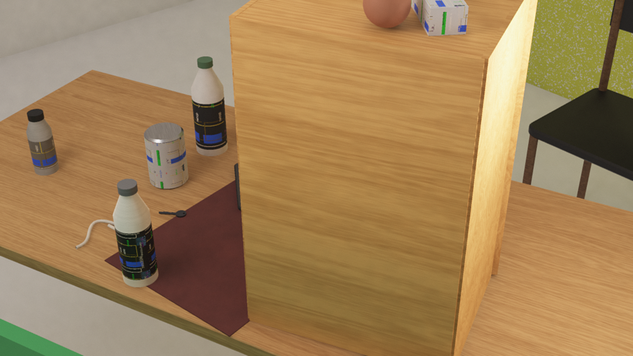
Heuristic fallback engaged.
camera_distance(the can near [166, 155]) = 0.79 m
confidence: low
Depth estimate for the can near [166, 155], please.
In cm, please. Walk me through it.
Real size: about 12.6 cm
Opposite edges: (162, 122), (169, 189)
Apparent size = sqrt((169 - 162)^2 + (189 - 122)^2) = 67 px
Focal length: about 830 px
Distance from the camera = focal length * real size / apparent size = 830 * 12.6 / 67 = 156.1 cm
